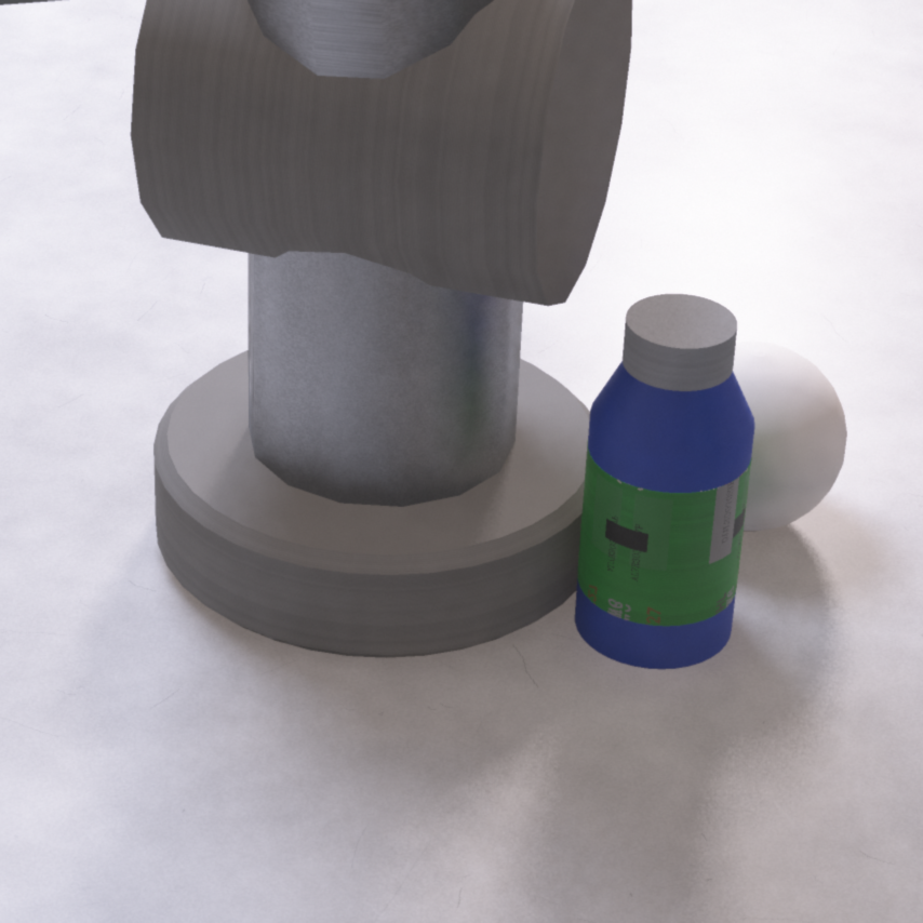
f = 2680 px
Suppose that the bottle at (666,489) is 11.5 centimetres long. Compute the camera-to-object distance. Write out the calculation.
Real size = 11.5 cm (your figure)
Opposite edges: (646, 668), (685, 294)
Size in pixels = sqrt((685 - 646)^2 + (668 - 294)^2) = 376 px
Depth = focal length * real size / size in pixels = 2680 * 11.5 / 376 = 82.0 cm
